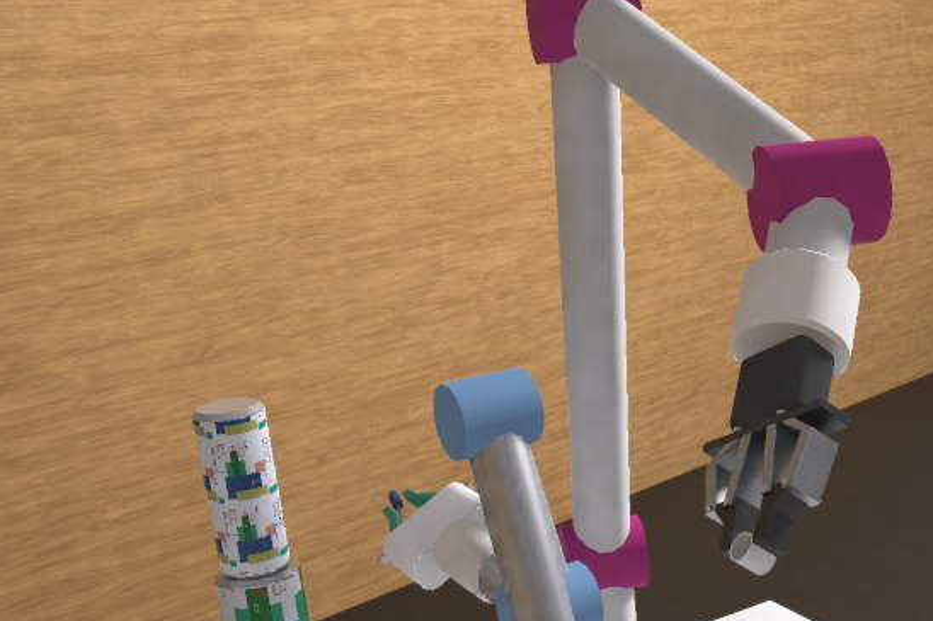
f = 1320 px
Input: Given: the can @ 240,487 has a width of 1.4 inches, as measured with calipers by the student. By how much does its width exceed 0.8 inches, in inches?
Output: 0.6 inches
